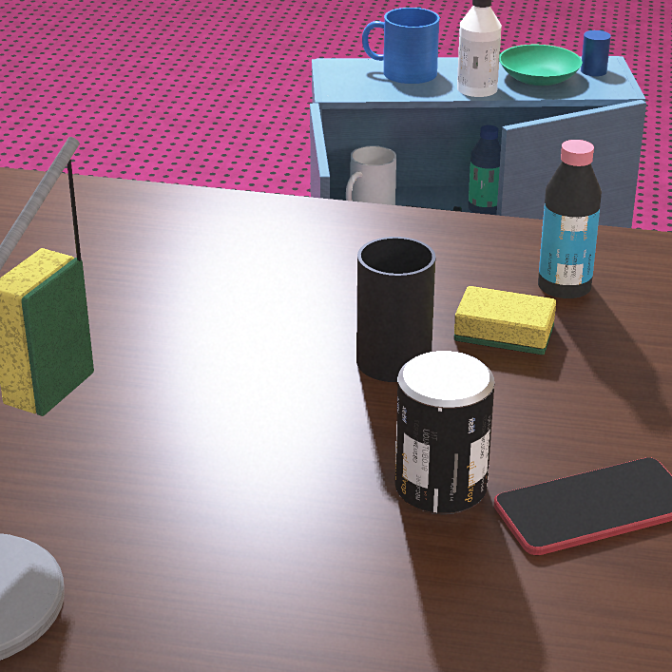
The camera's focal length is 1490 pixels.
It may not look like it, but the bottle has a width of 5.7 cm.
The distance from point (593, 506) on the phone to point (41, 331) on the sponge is 49.4 cm.
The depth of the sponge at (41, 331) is 119.5 cm.
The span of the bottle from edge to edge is 5.7 cm.
